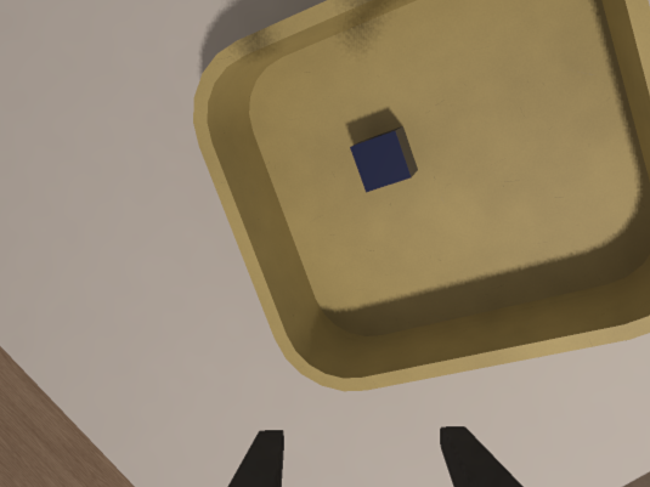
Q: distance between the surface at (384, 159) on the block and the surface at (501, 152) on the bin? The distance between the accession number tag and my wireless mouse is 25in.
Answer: It comes to 2.4in.
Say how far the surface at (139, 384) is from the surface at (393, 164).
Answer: Looks like 9.7in.
